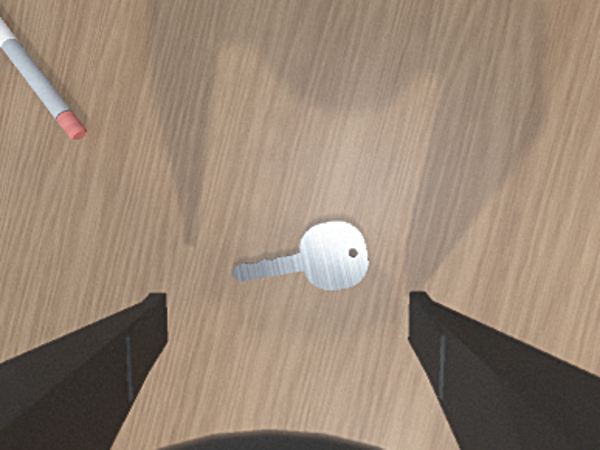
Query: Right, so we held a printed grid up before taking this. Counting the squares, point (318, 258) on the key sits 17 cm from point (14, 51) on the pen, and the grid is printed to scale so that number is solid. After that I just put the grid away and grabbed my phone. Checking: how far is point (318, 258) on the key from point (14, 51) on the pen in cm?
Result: I get 17 centimeters.
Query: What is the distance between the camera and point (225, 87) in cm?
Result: Depth: 16.6 centimeters.
